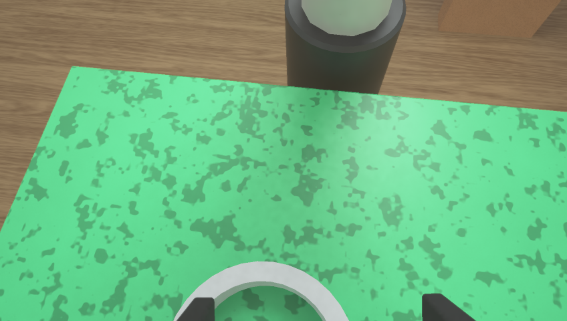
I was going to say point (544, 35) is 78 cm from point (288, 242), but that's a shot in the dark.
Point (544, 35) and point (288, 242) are 161.4 cm apart.
